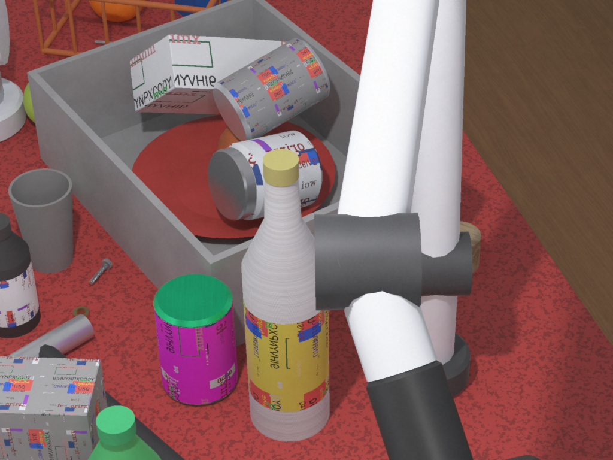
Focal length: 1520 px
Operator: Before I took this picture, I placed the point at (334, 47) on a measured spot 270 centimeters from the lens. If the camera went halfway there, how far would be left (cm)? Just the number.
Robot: 135
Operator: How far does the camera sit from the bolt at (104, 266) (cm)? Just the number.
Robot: 223.2
